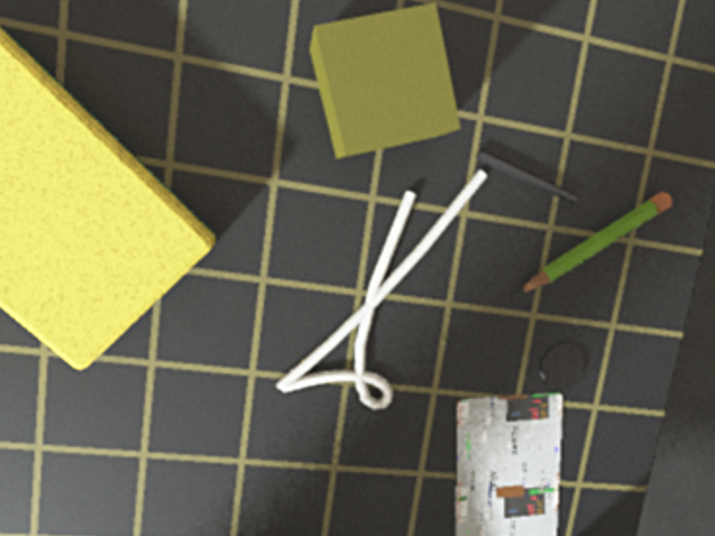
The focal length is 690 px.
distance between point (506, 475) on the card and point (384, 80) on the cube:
197 mm
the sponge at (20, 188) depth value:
268 mm
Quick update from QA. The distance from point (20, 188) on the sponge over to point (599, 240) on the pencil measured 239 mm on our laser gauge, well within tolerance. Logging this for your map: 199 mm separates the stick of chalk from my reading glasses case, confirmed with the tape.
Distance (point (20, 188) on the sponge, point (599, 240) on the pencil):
239 mm
